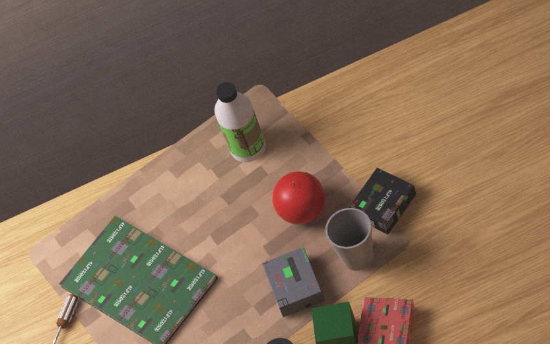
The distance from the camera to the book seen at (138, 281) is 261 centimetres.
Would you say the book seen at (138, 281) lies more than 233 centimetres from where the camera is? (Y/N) Y
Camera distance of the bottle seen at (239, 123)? approximately 261 centimetres
